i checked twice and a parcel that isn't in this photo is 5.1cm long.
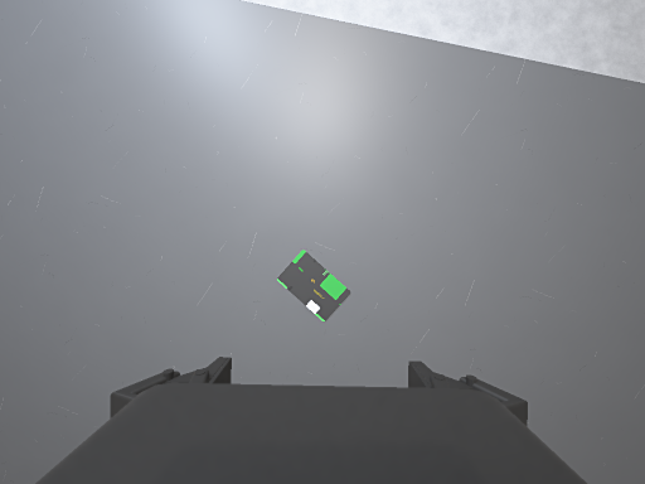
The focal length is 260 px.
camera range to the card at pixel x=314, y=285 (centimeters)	34.4
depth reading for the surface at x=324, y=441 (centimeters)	6.6
